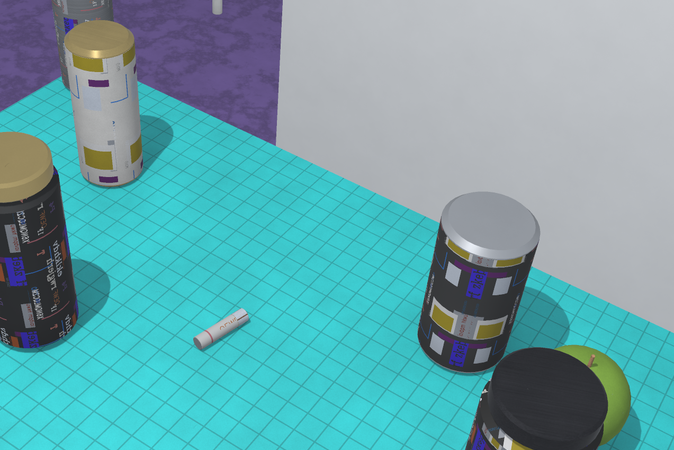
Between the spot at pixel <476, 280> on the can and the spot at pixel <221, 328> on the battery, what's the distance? About 191 mm
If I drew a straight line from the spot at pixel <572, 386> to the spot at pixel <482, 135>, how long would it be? About 720 mm
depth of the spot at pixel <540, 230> About 1212 mm
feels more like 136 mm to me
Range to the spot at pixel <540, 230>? About 1212 mm
